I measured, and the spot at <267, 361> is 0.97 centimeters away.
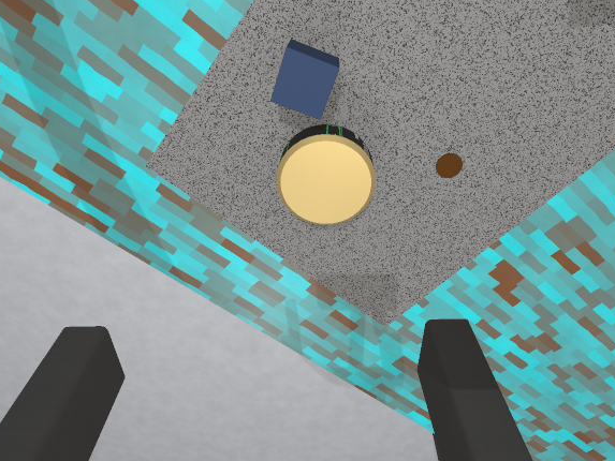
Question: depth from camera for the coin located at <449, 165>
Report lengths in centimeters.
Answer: 38.1 centimeters.

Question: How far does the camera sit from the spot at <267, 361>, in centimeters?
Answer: About 177.2 centimeters, going by the photo. Is 0.97 centimeters a typo?

